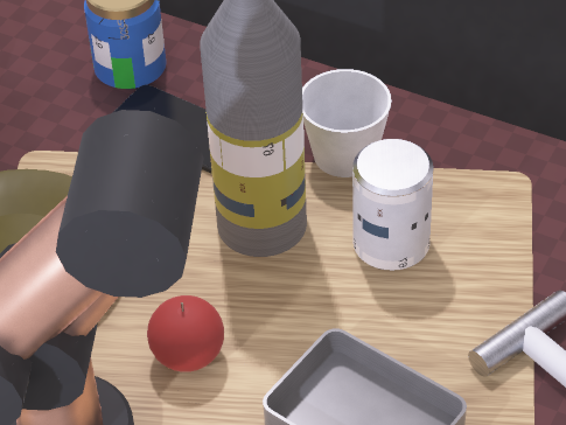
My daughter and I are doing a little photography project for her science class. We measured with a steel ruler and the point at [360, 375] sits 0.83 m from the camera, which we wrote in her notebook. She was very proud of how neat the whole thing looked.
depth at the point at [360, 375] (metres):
0.83
